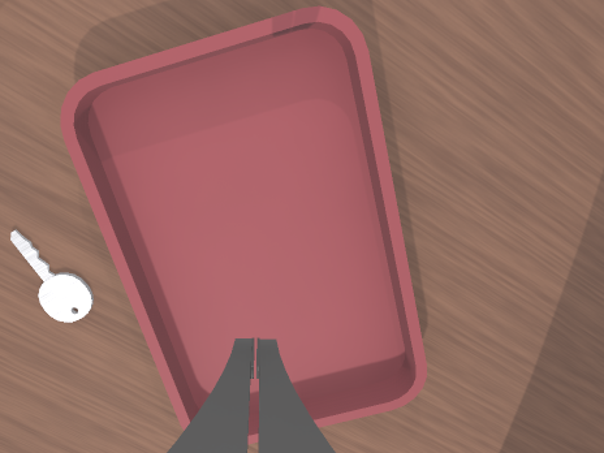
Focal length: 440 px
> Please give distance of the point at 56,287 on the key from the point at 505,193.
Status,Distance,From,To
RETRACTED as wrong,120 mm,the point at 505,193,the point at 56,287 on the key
238 mm
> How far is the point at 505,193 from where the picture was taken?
237 mm
